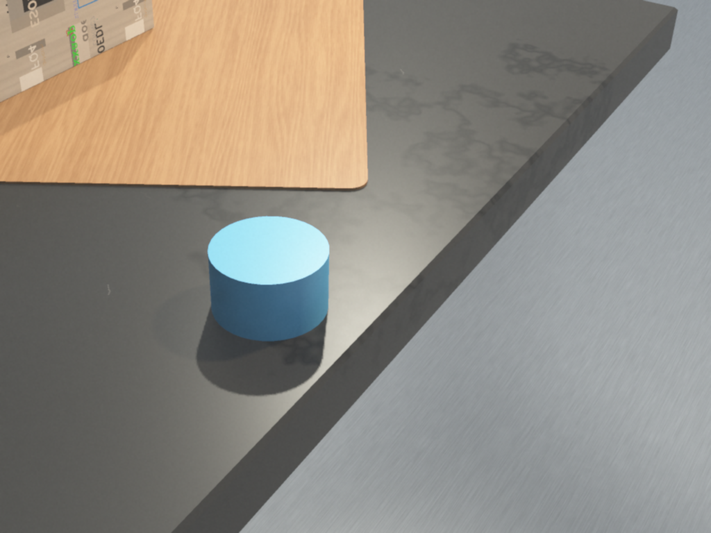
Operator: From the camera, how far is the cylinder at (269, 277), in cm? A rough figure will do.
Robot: 37 cm
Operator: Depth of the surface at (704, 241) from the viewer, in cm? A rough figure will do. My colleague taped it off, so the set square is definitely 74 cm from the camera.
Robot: 178 cm
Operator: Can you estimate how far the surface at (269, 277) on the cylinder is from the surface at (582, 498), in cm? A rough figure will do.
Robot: 102 cm
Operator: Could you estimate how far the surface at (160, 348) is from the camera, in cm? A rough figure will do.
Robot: 38 cm
